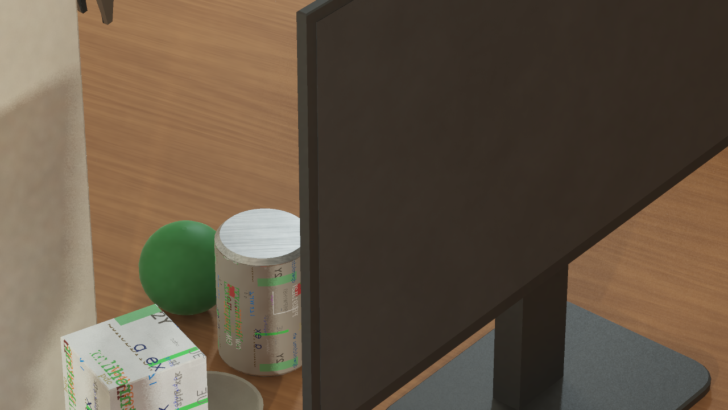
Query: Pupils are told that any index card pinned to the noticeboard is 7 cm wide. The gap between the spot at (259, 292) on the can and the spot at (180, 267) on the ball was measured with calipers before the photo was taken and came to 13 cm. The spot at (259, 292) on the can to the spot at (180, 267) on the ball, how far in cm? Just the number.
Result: 13
